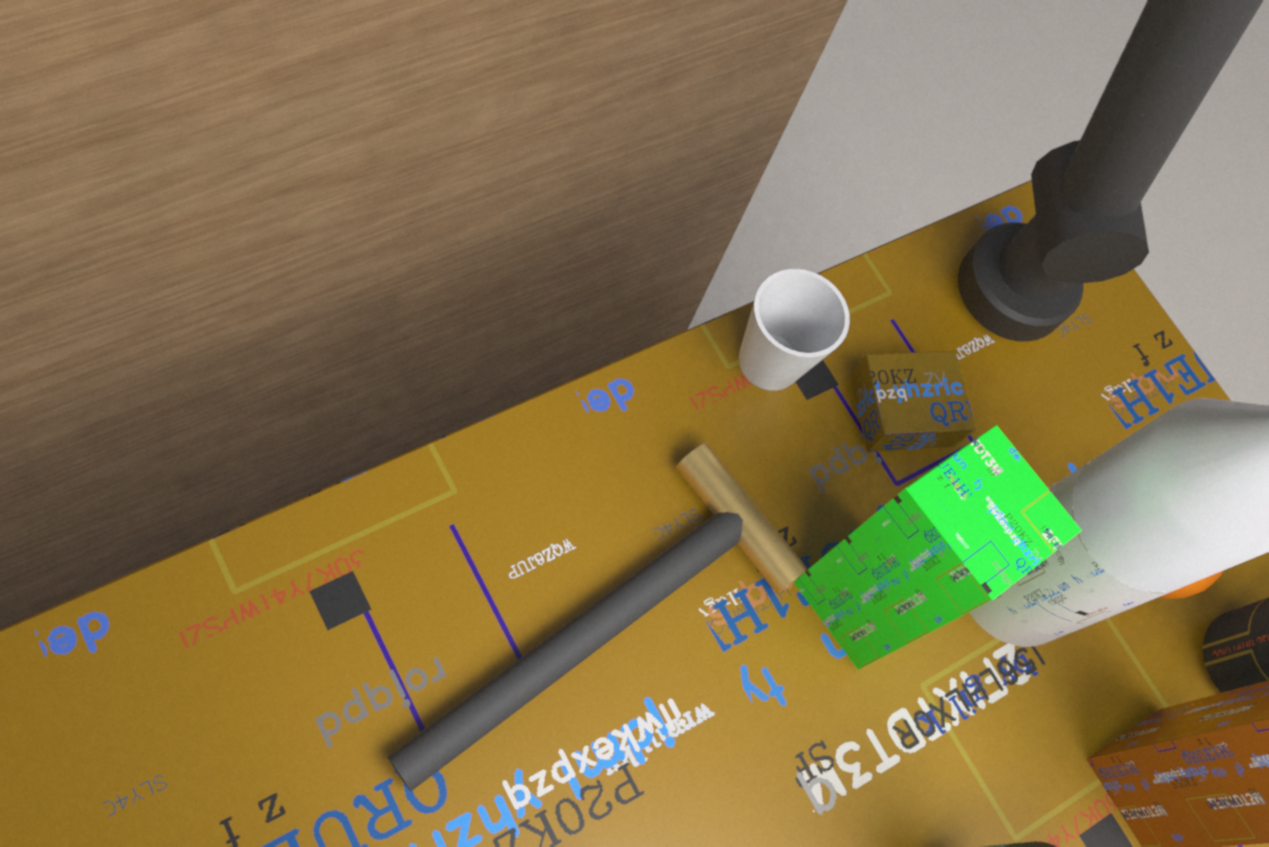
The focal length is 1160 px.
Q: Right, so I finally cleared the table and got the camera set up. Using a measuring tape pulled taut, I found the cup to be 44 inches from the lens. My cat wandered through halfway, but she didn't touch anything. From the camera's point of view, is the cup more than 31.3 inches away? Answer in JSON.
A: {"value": true}
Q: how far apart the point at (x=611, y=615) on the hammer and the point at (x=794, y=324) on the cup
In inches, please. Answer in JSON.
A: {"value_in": 13.4}
